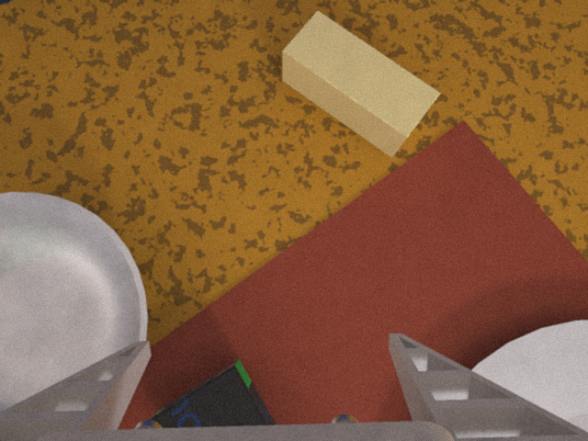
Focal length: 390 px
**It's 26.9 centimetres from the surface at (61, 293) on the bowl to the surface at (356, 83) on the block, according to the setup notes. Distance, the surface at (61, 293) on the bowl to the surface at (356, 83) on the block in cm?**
26.9 centimetres

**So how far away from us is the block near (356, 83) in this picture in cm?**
~28.9 centimetres

